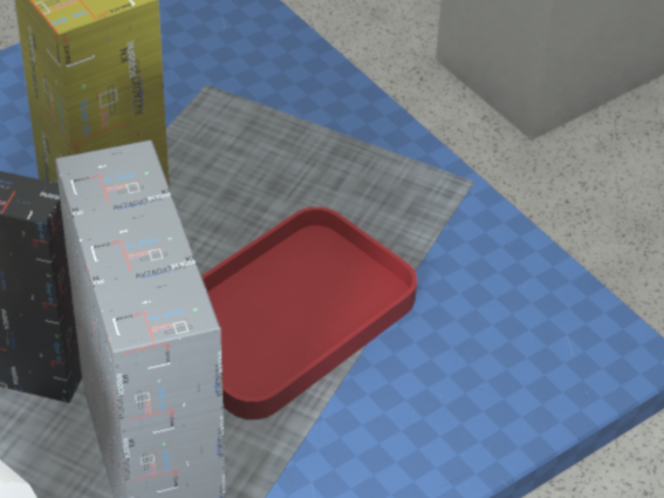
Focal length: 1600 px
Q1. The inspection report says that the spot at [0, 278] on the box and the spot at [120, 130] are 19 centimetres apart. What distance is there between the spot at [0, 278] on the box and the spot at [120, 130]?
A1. 19 centimetres

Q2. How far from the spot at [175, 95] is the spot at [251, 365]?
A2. 34 centimetres

